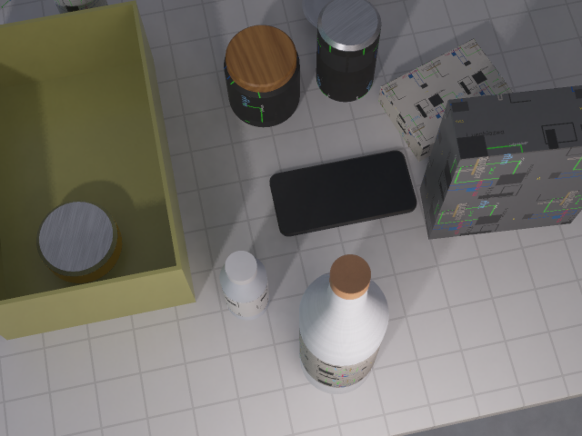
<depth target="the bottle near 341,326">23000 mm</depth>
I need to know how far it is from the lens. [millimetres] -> 23000 mm can't be right. It looks like about 734 mm.
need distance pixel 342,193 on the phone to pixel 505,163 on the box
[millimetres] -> I'd say 234 mm.
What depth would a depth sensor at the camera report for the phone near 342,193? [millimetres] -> About 1006 mm from the camera.
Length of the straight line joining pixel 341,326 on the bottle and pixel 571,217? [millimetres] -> About 366 mm, straight-line.
